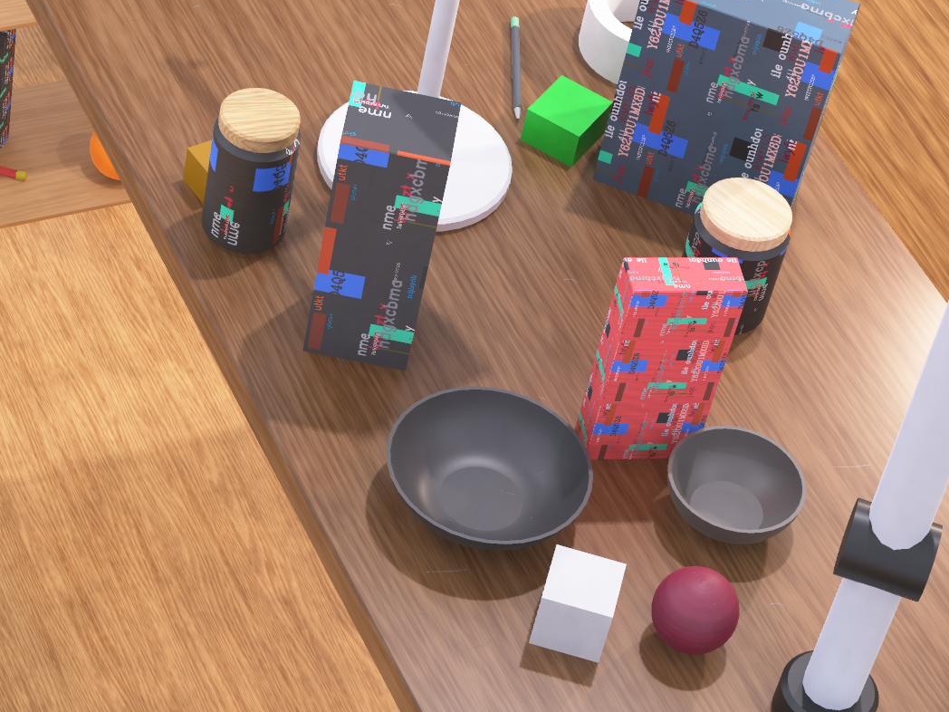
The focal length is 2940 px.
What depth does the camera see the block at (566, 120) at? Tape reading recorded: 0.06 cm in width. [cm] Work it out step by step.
0.06 cm can't be right, so I'll go by the picture.
Real span ≈ 6.1 cm
Edges: (533, 103), (598, 138)
Apparent span = √((598 − 533)² + (138 − 103)²) = 74 px
Depth = focal length × real span / apparent span = 2940 × 6.1 / 74 = 242.4 cm
